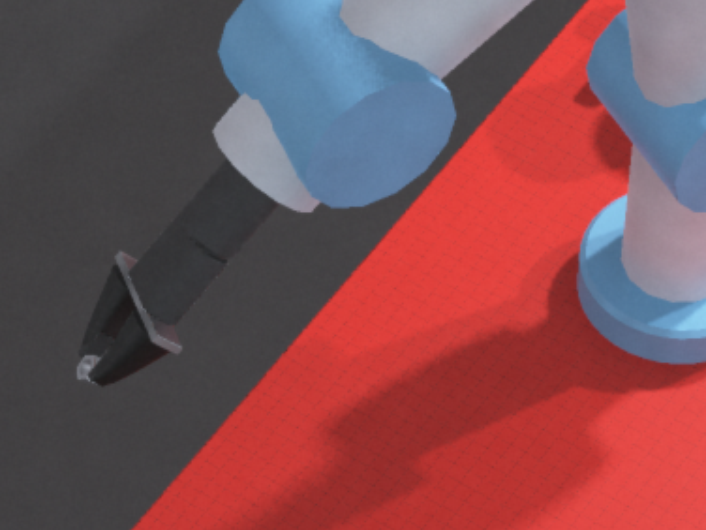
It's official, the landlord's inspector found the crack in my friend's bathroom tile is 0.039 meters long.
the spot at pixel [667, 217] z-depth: 2.8 meters.
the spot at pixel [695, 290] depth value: 2.9 meters.
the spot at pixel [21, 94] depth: 4 meters.
